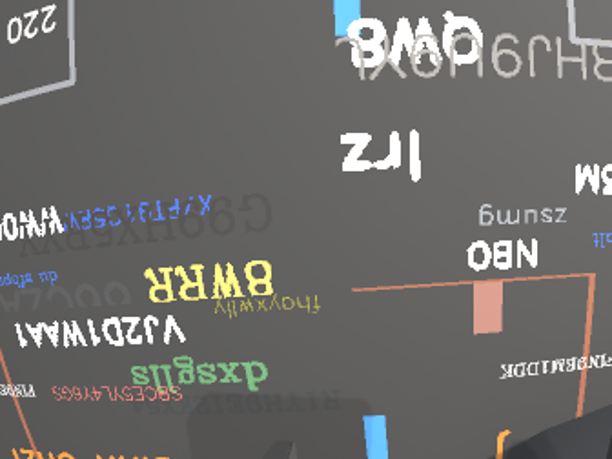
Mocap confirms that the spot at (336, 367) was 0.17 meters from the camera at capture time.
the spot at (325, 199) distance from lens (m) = 0.159
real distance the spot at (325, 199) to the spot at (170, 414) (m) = 0.099
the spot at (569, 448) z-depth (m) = 0.15
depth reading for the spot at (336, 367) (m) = 0.17
